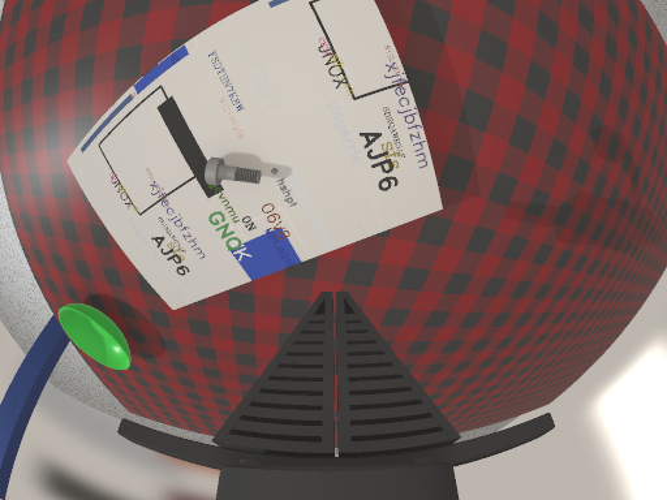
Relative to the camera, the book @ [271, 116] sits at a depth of 5 inches.
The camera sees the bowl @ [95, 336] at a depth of 10 inches.
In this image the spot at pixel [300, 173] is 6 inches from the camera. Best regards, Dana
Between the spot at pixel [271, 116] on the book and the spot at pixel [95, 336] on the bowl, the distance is 17 inches.
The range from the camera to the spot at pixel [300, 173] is 6 inches.
